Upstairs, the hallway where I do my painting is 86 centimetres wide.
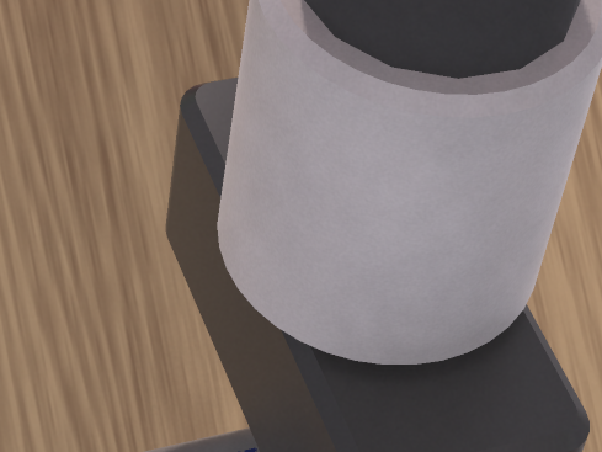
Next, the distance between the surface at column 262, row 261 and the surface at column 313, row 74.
5.8 centimetres

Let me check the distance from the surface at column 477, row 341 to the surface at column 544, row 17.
8.6 centimetres

